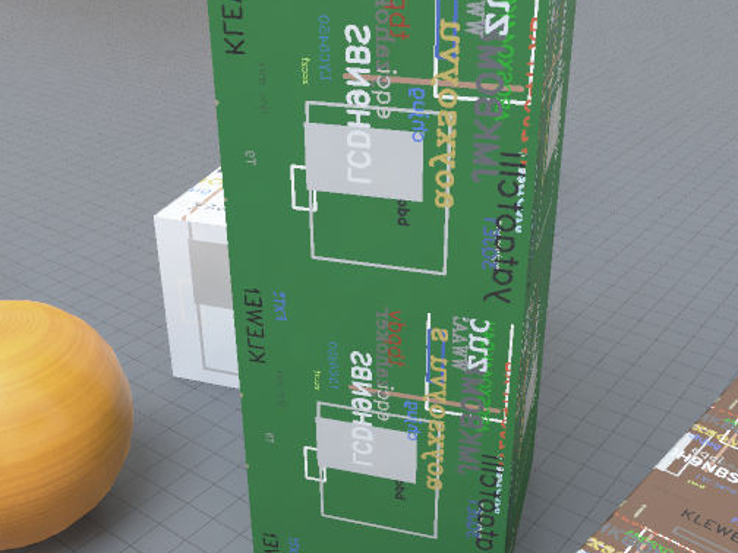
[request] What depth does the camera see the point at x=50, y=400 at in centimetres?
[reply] Approx. 26 centimeters.
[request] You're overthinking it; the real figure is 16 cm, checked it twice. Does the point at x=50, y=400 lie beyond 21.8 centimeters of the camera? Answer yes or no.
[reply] No.
